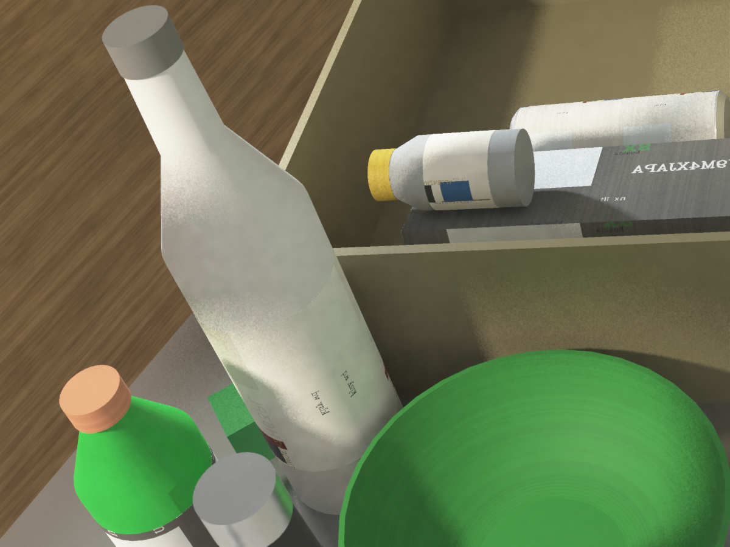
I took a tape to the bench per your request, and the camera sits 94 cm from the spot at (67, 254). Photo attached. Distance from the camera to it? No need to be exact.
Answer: Based on your figure, 94 cm.
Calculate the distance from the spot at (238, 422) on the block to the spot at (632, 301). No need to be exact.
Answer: 21 cm
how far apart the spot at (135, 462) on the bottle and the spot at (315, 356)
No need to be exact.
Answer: I get 9 cm.
